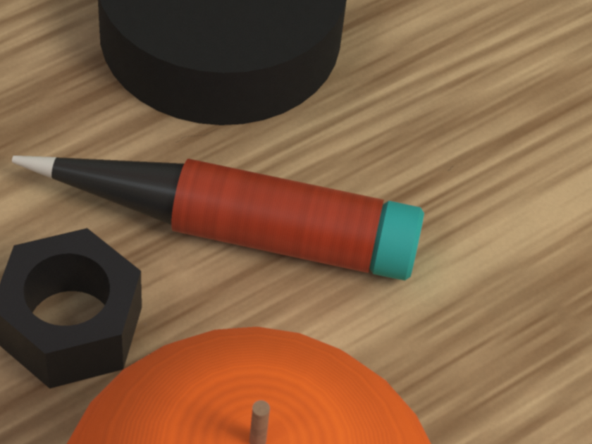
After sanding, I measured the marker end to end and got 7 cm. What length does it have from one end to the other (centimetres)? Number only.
7
